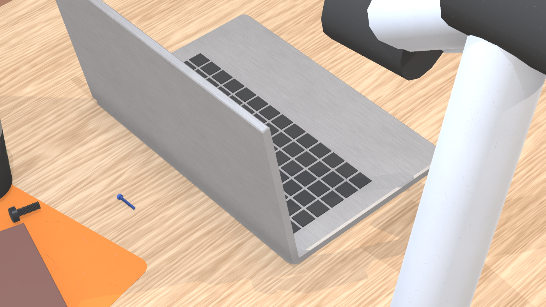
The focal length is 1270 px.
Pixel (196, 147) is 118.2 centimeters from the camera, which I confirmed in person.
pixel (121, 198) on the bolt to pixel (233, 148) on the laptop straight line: 18.5 centimeters.
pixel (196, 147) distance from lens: 118.2 centimeters.
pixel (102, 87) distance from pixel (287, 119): 19.2 centimeters.
